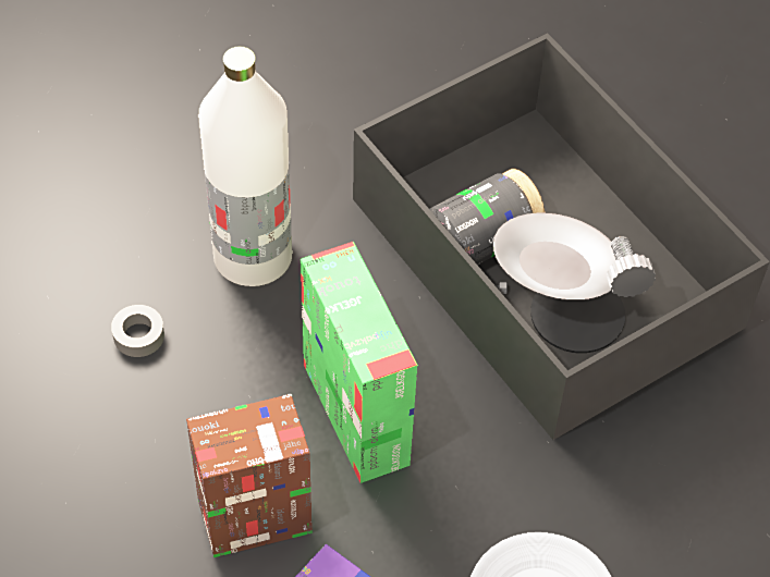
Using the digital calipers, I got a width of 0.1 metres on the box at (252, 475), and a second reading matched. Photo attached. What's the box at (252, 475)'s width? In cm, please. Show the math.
Actual size = 10.0 cm (your figure)
There's nothing to calculate: the width is 10.0 cm.
